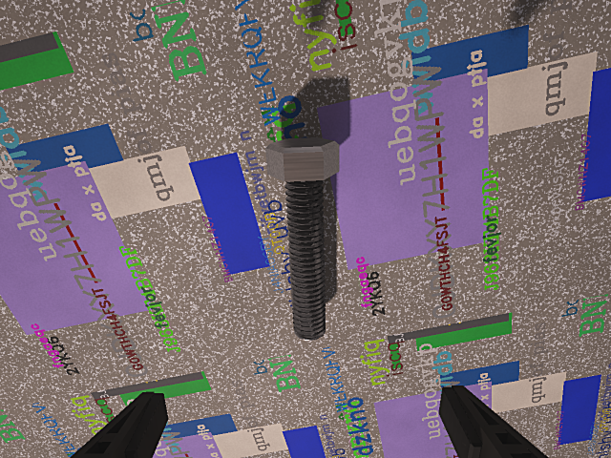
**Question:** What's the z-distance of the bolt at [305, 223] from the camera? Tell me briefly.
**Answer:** It's 0.14 m away.

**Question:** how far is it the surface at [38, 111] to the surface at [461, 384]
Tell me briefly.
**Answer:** I'd say 0.25 m.

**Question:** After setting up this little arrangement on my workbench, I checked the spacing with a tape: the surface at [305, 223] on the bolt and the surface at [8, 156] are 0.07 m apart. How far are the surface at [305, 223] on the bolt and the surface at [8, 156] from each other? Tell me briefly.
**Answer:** According to the information above, 0.07 m.

